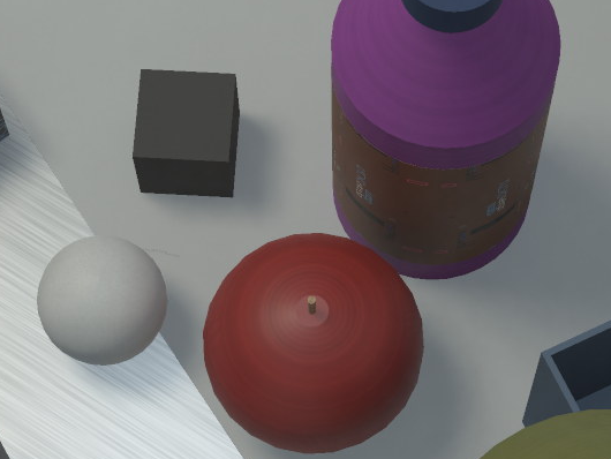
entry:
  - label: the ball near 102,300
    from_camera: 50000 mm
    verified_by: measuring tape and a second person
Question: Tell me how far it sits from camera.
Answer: Roughly 713 mm. The 50000 mm figure must have the wrong number or unit.

